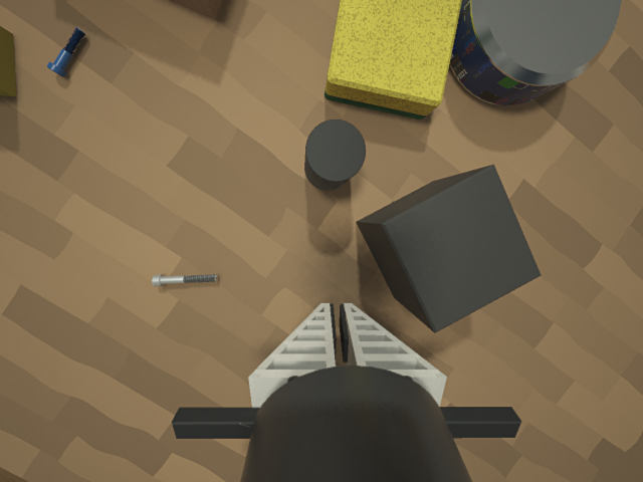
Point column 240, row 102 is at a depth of 165 mm.
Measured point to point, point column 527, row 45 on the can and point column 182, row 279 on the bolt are 234 mm apart.
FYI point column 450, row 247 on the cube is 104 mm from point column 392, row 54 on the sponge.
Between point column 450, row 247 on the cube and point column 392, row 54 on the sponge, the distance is 104 mm.
